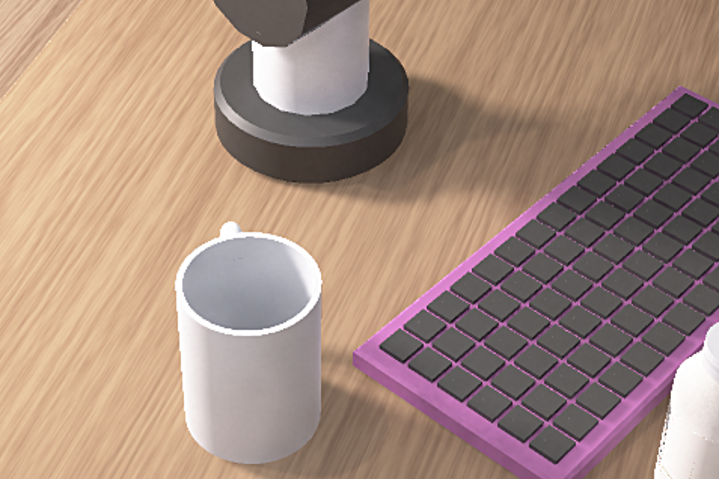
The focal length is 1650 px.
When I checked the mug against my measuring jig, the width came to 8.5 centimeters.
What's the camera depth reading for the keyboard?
112.4 centimeters
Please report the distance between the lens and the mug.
98.6 centimeters
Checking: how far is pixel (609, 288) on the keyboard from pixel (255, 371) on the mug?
28.1 centimeters
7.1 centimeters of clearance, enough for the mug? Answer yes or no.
No
